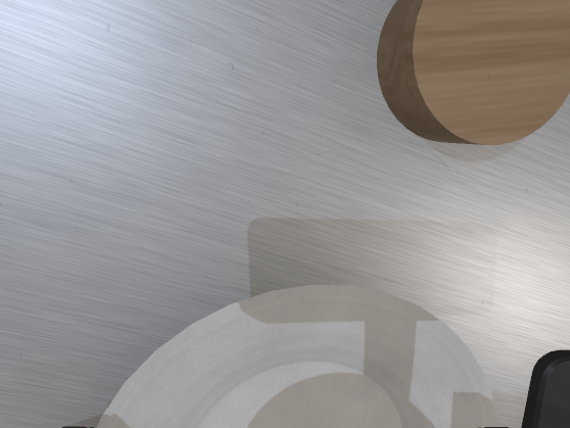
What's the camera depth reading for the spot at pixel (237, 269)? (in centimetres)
Roughly 15.3 cm
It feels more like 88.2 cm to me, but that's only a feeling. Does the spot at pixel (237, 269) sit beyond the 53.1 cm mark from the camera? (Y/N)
N
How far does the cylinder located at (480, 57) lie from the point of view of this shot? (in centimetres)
Roughly 13.1 cm
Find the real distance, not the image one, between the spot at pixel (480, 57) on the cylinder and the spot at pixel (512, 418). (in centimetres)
Roughly 15.3 cm
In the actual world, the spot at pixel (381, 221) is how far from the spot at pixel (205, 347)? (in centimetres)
Roughly 7.5 cm
